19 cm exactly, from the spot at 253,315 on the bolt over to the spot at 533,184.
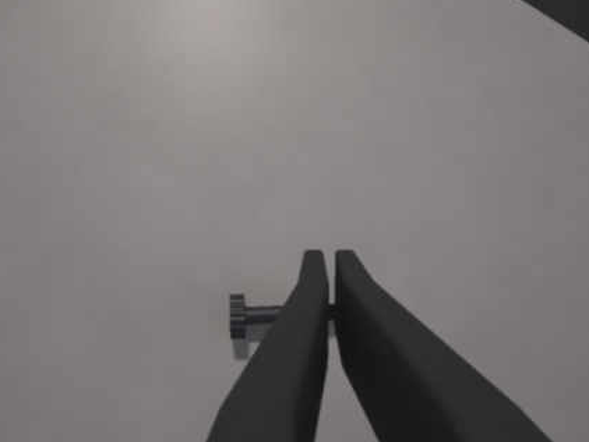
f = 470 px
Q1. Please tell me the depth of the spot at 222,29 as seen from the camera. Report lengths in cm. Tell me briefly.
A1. 29.1 cm from the camera.

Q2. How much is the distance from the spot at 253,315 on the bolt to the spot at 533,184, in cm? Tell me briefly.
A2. It comes to 19 cm.

